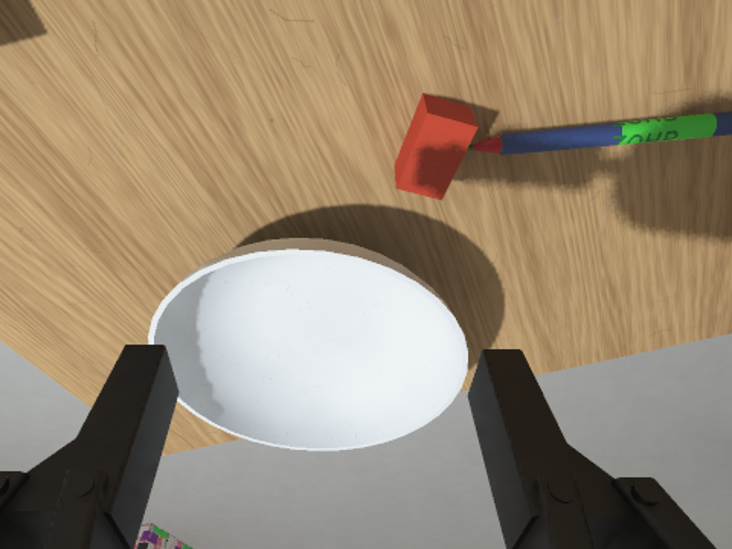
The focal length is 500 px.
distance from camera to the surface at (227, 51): 20 centimeters.
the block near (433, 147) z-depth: 21 centimeters.
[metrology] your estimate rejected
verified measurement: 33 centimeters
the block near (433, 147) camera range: 33 centimeters.
